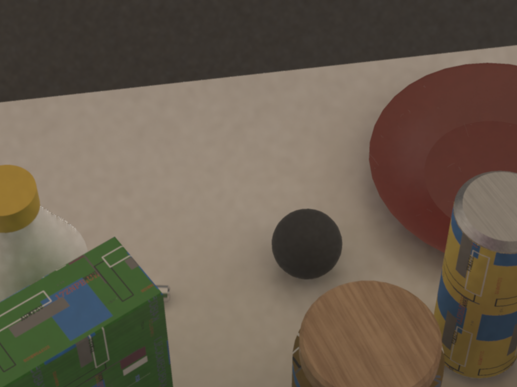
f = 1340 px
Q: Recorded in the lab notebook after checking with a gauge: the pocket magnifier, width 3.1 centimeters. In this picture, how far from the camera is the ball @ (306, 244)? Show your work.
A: Physical span ≈ 4.2 cm
Edges: (282, 219), (332, 269)
Span in the image = √((332 - 282)² + (269 - 219)²) = 71 px
Distance from the camera = focal length × physical span / span in the image = 1340 × 4.2 / 71 = 79.3 cm
